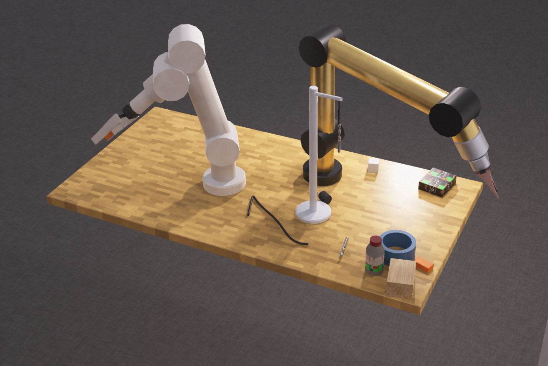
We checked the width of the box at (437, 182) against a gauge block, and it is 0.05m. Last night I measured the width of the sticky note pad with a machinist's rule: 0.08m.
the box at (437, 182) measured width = 0.05m
